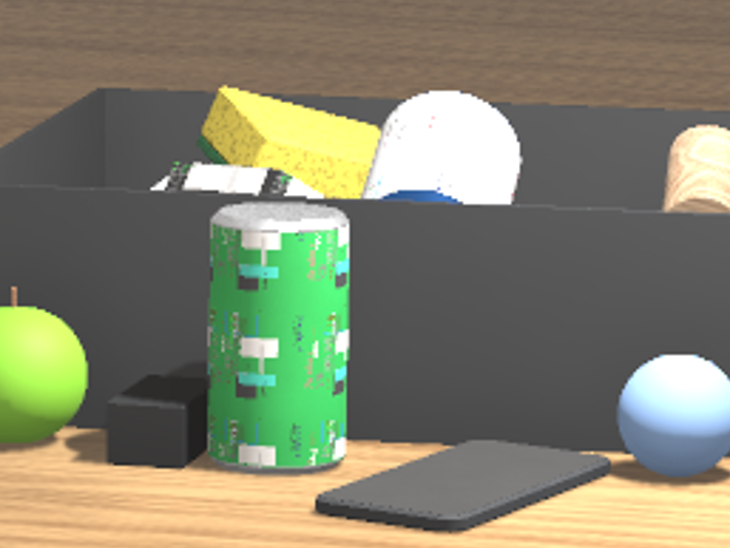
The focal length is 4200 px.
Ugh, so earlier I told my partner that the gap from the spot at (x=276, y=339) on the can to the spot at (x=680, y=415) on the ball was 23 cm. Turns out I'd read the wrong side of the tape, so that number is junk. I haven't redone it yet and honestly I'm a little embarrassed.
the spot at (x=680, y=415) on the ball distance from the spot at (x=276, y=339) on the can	19 cm.
